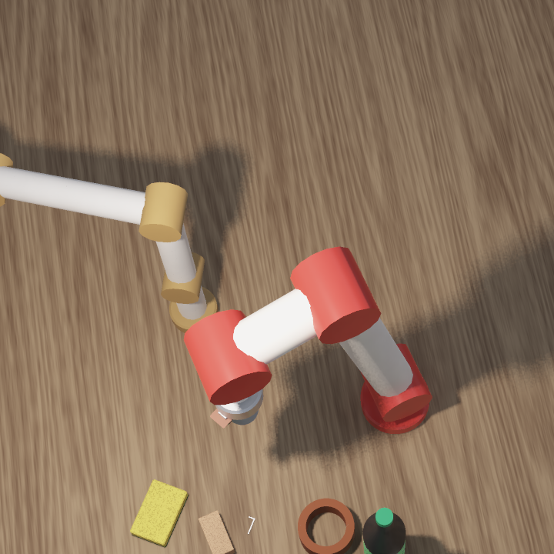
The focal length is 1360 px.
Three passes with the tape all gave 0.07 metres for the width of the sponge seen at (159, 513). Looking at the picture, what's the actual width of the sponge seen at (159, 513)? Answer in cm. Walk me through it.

True size = 7.0 cm (as stated)
Answer: 7.0 cm
